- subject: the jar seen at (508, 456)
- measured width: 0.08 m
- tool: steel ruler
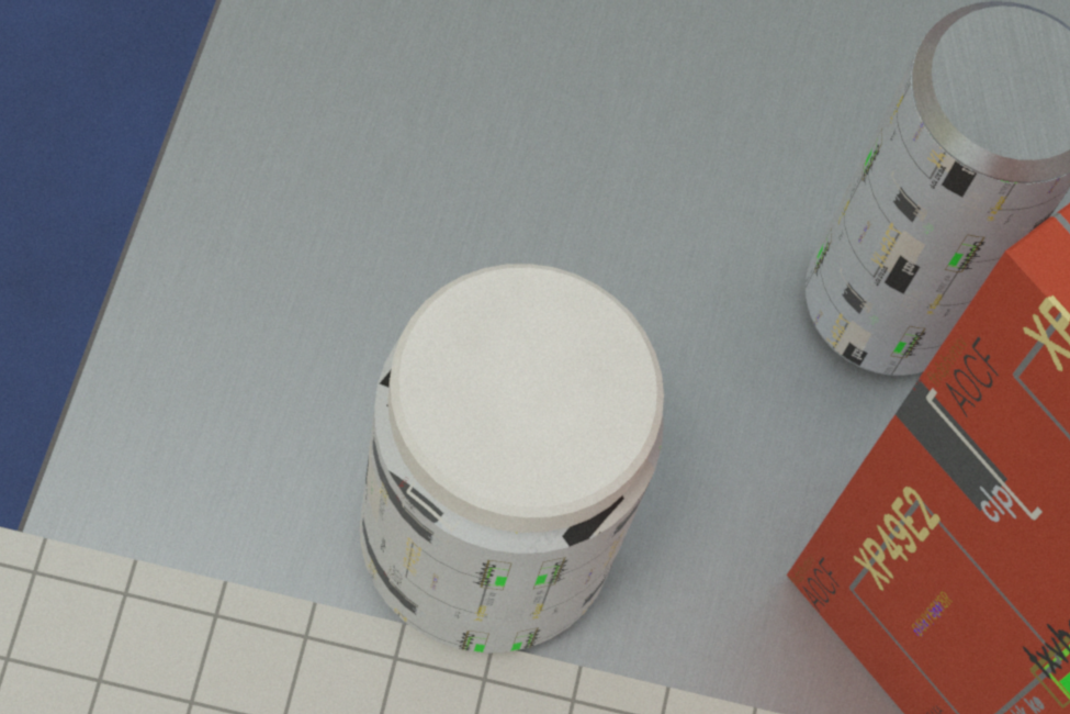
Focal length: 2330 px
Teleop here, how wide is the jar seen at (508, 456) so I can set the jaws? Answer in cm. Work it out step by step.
Real size = 8.0 cm (your figure)
So the width is 8.0 cm.
